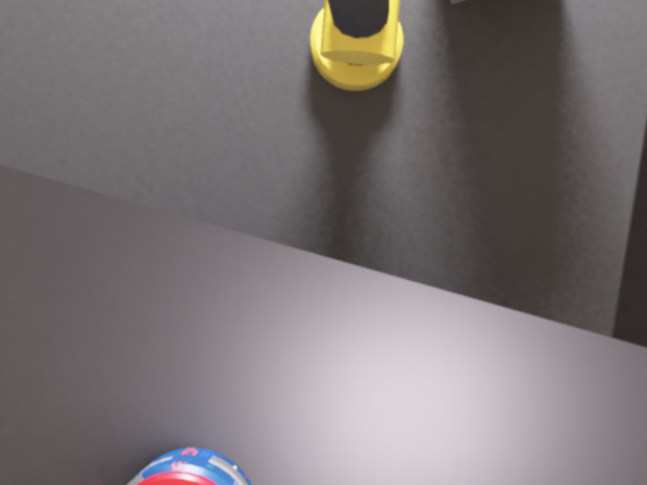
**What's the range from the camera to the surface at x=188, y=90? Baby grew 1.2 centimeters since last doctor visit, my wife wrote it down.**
128.7 centimeters

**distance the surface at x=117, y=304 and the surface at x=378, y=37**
39.7 centimeters

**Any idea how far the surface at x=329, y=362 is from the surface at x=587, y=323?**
50.1 centimeters

